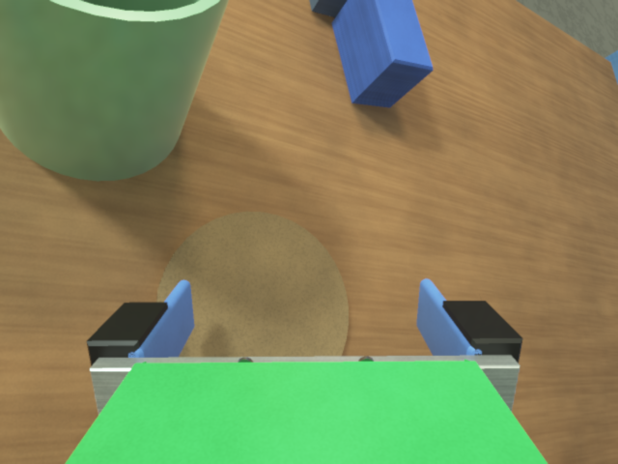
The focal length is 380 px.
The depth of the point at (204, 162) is 208 mm.
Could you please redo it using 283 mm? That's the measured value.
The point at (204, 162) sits 283 mm from the camera.
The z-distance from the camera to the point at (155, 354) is 166 mm.
